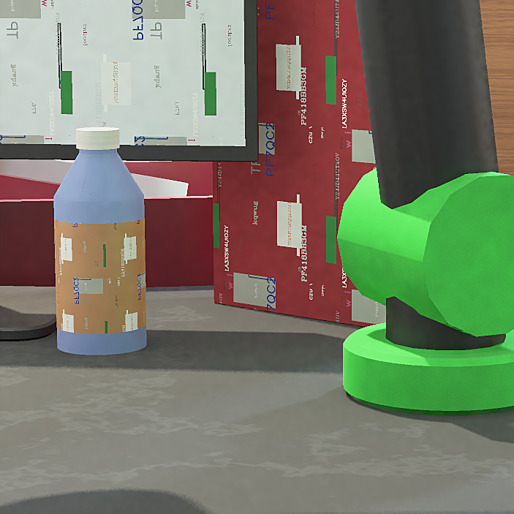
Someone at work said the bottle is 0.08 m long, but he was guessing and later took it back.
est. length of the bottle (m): 0.16
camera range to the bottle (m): 1.22
